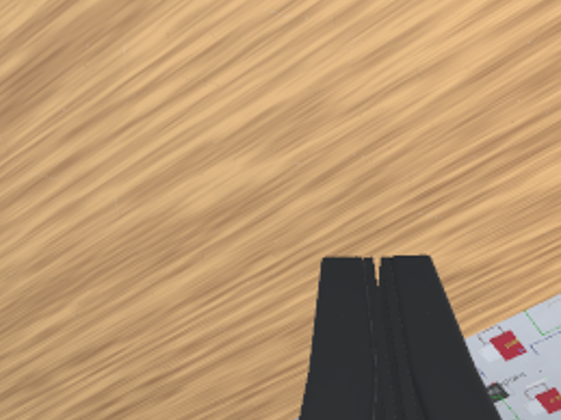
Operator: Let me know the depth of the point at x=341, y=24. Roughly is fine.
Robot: Roughly 0.36 meters from the viewpoint.
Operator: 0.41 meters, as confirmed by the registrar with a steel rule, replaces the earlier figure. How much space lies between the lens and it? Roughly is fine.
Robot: 0.41 meters from the camera.
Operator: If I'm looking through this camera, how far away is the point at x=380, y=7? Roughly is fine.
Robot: That's 0.4 meters.
